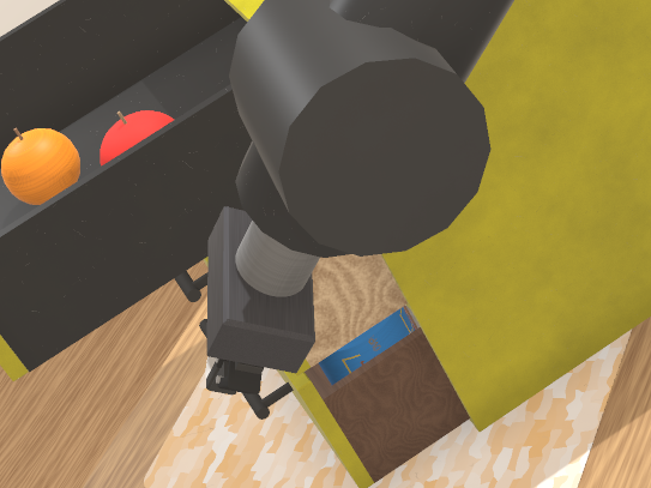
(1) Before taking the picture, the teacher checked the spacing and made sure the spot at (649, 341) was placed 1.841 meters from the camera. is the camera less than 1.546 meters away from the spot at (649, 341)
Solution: no
